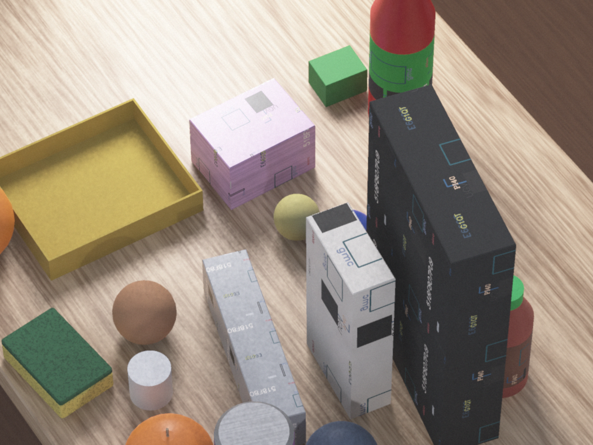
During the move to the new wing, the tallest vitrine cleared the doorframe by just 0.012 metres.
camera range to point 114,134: 2.62 metres
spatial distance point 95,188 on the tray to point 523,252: 0.4 metres
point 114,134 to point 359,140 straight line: 0.23 metres
